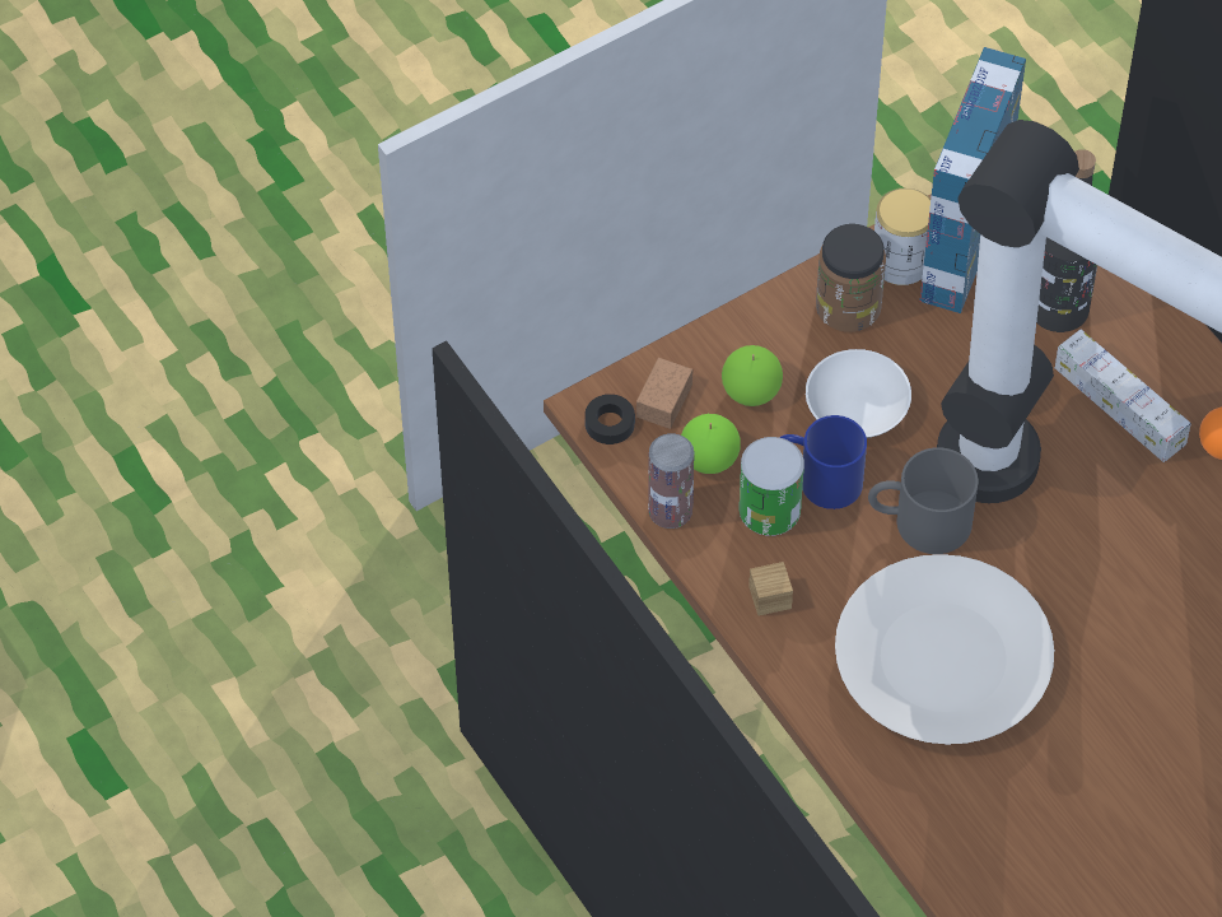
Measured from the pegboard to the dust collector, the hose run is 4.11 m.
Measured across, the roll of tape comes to 0.06 m.
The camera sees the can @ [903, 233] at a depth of 4.74 m.
